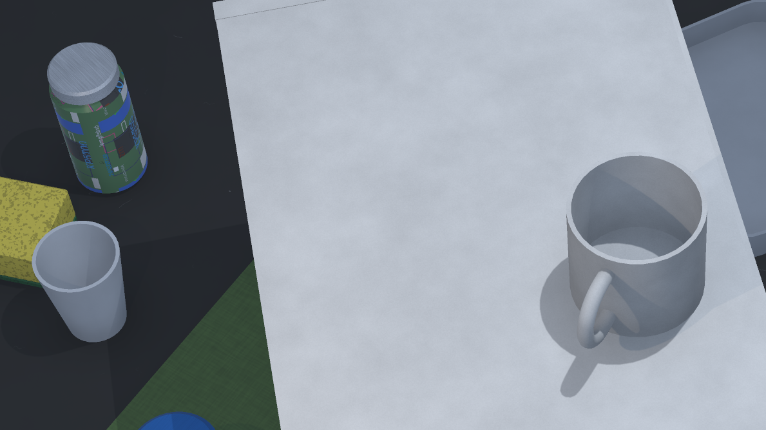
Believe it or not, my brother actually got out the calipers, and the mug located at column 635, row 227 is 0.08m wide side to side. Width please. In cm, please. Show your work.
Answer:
Real size = 8.0 cm (as stated)
So the width is 8.0 cm.
